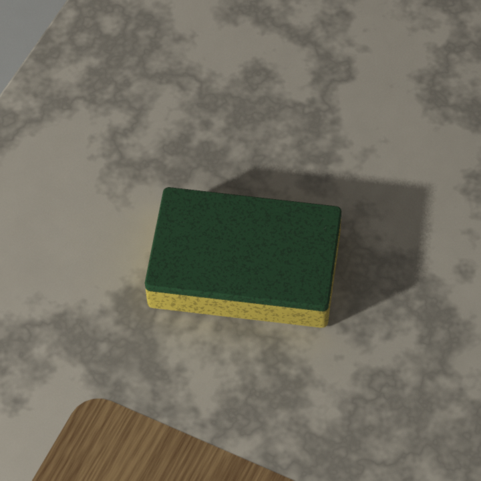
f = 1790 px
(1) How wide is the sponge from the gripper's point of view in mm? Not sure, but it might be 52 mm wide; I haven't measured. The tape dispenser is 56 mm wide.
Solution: 68
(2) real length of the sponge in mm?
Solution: 100
